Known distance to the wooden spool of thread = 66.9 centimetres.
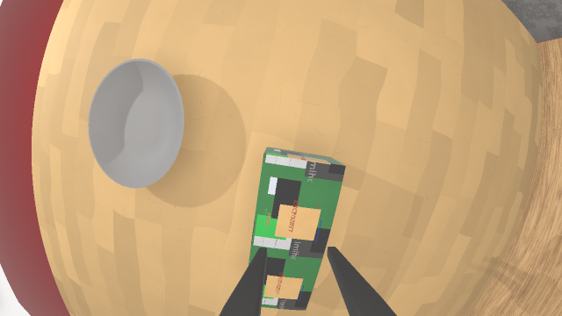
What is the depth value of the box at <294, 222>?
about 20.2 centimetres
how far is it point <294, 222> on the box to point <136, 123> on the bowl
about 23.2 centimetres
